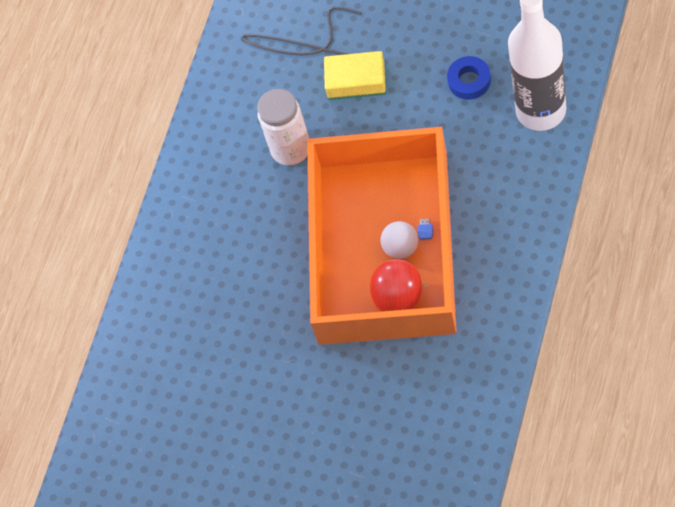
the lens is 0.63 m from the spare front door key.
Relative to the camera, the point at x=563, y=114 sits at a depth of 2.87 m.
